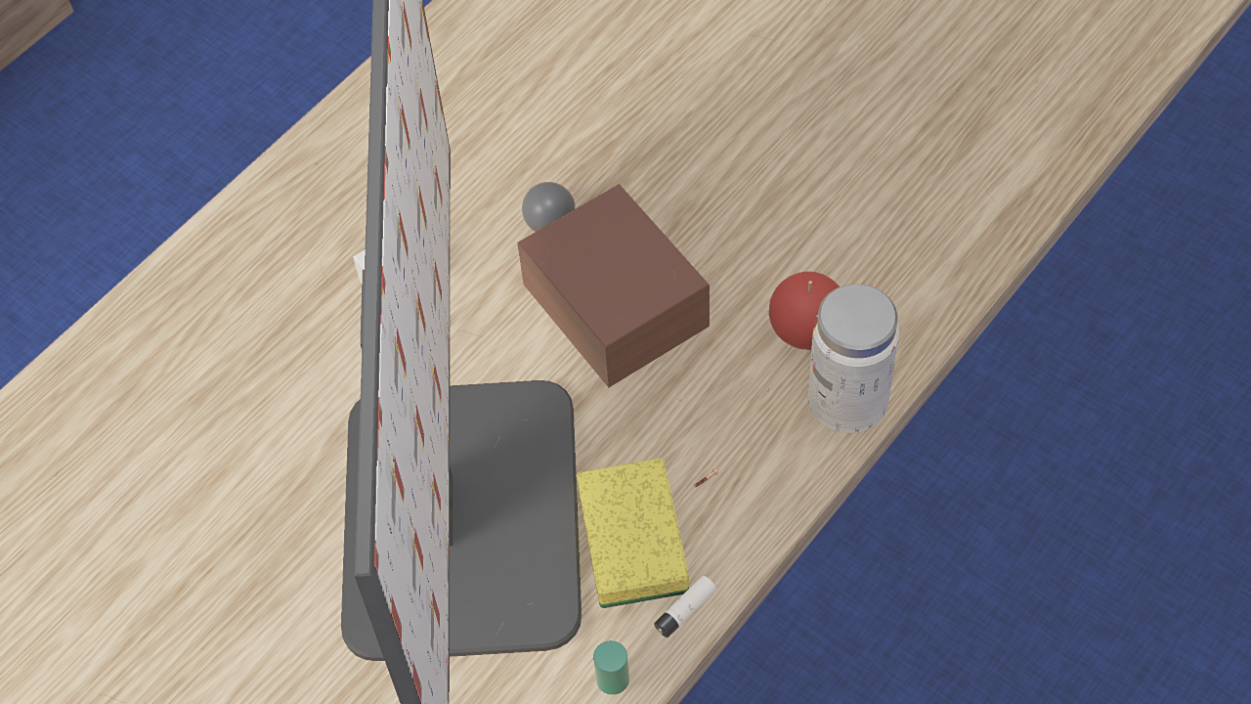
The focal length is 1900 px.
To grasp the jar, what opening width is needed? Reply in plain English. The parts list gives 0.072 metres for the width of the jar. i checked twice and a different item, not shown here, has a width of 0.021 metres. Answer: Measured across, the jar comes to 0.072 metres.
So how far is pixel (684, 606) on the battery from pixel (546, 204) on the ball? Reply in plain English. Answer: The vector from pixel (684, 606) on the battery to pixel (546, 204) on the ball has a length of 0.433 metres.
